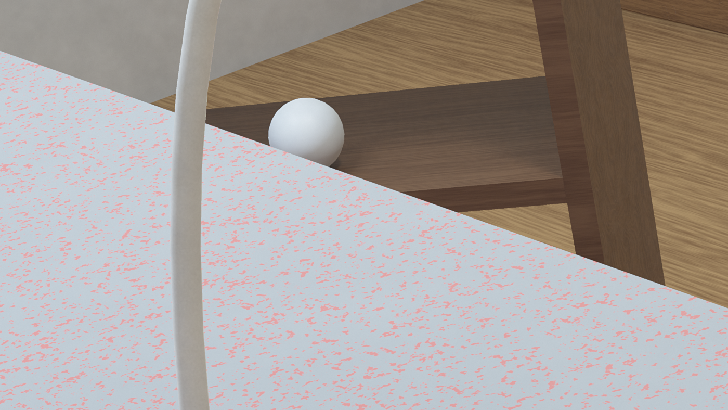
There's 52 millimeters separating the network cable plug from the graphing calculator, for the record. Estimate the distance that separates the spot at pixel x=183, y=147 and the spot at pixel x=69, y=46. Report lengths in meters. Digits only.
3.108
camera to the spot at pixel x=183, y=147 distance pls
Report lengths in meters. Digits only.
0.753
